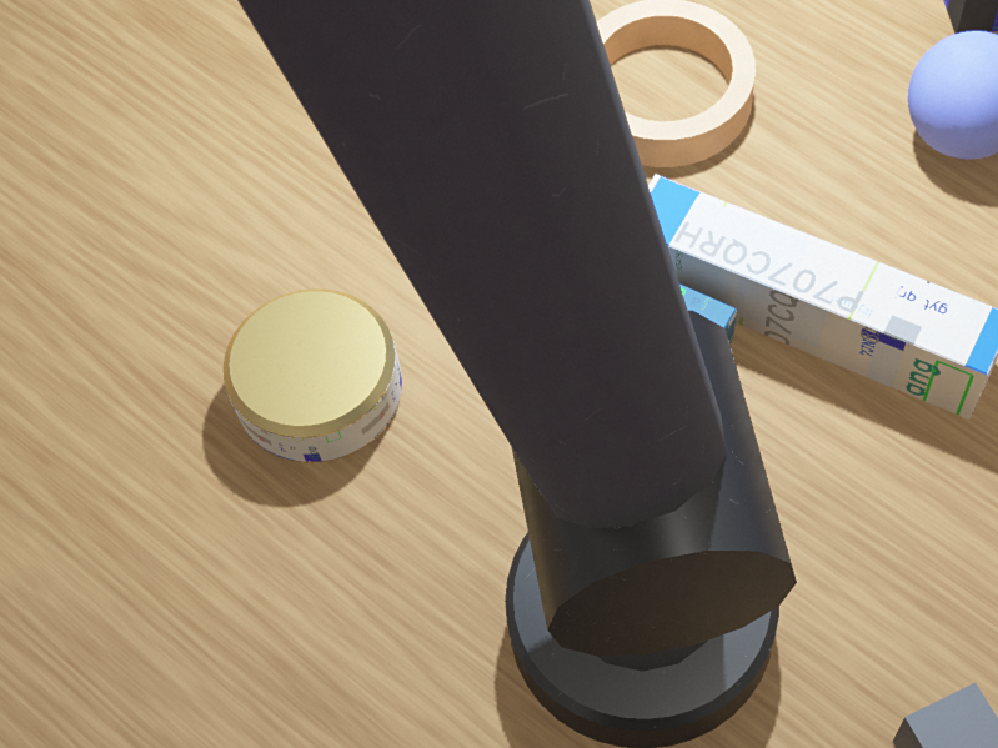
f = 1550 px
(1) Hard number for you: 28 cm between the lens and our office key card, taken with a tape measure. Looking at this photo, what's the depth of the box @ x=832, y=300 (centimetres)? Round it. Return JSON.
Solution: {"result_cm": 76}
